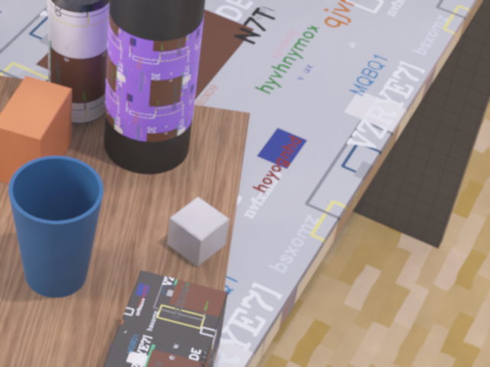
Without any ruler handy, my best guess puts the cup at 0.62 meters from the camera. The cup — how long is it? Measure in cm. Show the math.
Depth ≈ 96.7 cm
Opposite edges: (49, 156), (75, 292)
Span in pixels = sqrt((75 - 49)^2 + (292 - 156)^2) = 138 px
Focal length ≈ 1250 px
Physical span = depth * span in pixels / focal length = 96.7 * 138 / 1250 = 10.7 cm
